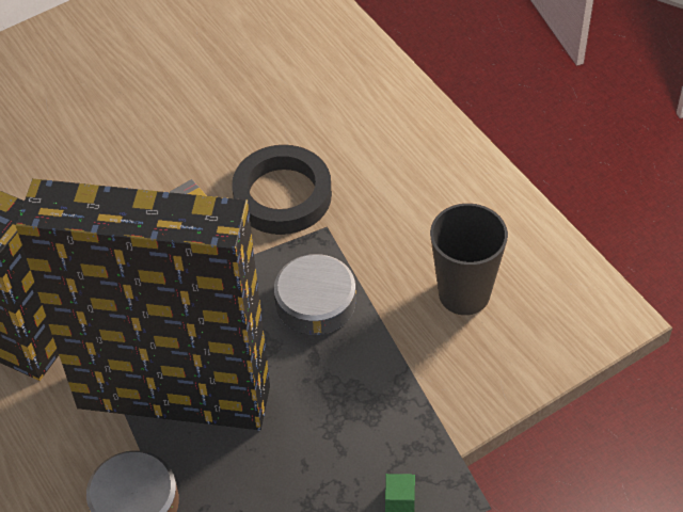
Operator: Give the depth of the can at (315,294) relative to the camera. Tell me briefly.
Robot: Approximately 1.5 m.
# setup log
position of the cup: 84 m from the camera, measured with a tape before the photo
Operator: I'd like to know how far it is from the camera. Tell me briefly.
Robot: About 1.5 m, going by the photo. Is 84 m a typo?
